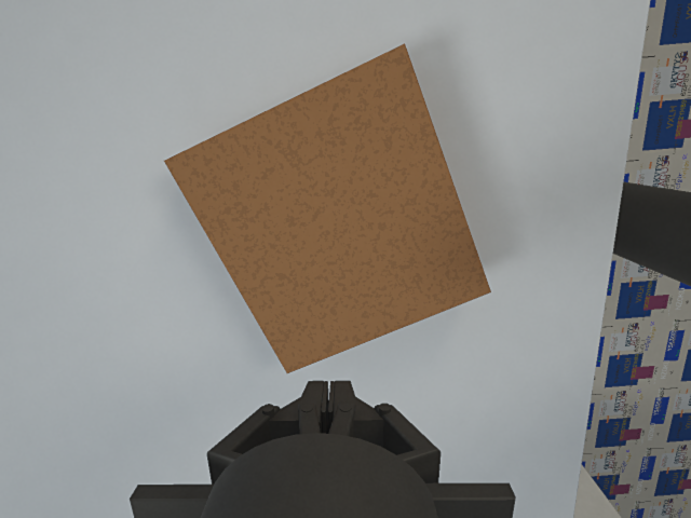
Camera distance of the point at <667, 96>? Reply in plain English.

Estimated at 107 cm.

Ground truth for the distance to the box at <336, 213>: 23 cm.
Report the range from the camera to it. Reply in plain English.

That's given as 23 cm.

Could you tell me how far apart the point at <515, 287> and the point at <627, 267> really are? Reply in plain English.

119 cm

